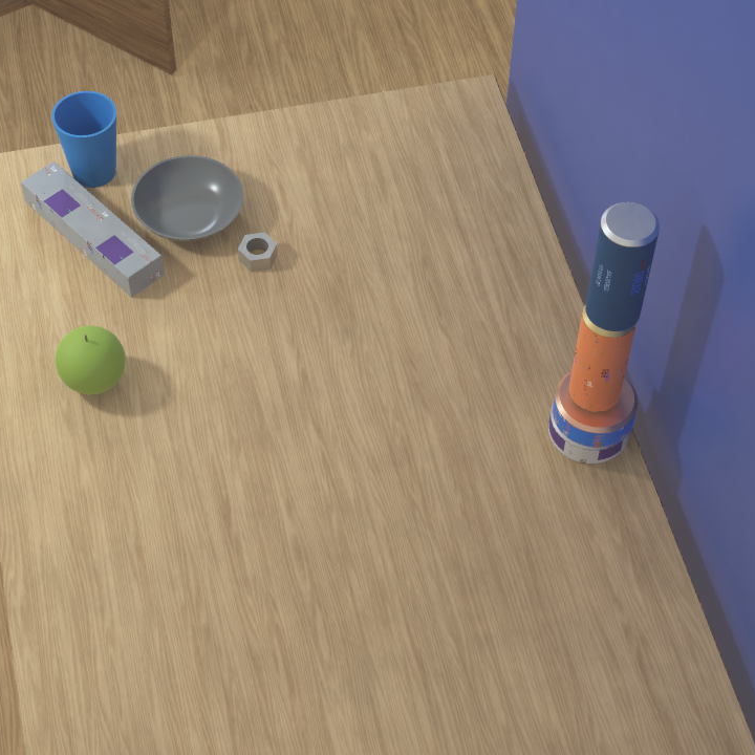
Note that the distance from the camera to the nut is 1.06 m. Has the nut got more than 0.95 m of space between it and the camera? yes
